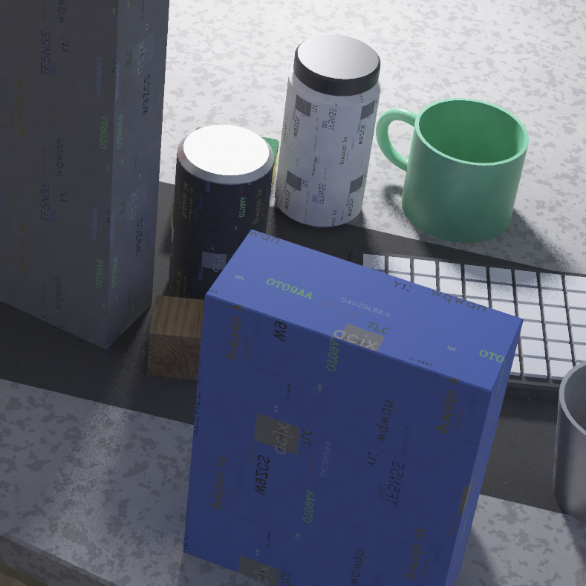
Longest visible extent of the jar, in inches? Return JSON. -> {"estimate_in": 5.8}
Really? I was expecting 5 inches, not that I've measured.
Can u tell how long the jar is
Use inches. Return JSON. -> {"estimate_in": 5.8}
